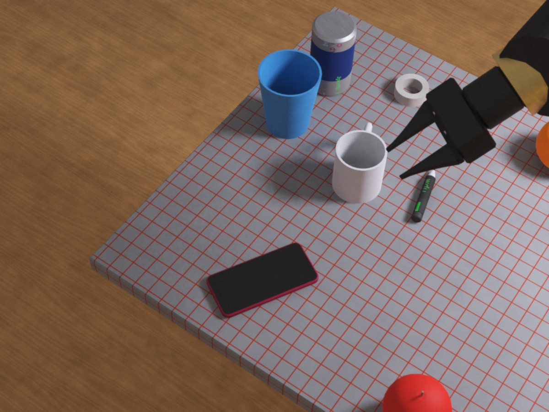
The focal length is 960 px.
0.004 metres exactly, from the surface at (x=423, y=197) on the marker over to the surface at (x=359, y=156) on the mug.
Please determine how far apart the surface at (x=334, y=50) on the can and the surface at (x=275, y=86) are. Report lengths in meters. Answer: 0.104 metres
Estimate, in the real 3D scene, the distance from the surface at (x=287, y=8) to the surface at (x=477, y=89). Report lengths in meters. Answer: 1.7 metres
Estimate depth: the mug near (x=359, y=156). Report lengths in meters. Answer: 1.4 metres
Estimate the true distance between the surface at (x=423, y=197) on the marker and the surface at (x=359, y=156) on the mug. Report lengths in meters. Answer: That 0.004 metres doesn't fit this picture. I'd estimate 0.112 metres.
